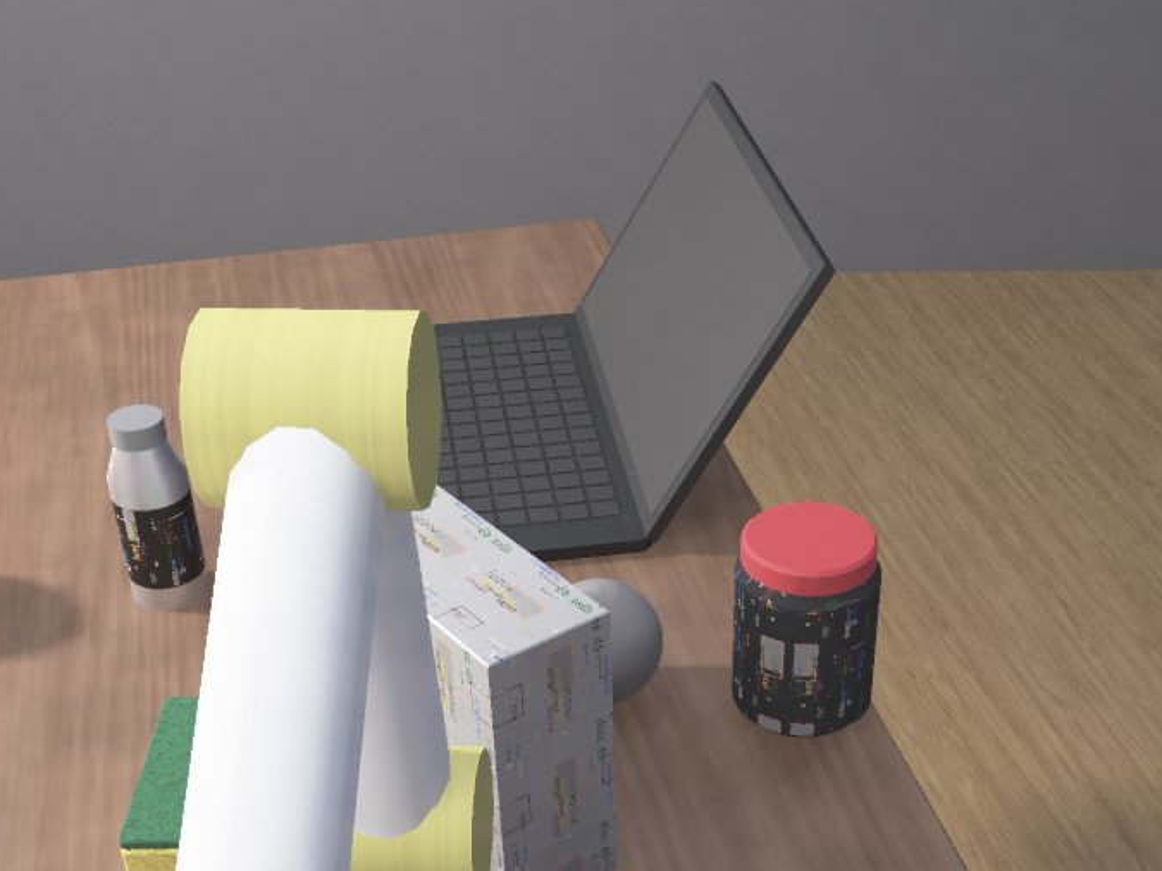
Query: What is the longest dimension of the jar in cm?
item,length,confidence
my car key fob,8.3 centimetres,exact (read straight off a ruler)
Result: About 11.8 centimeters.
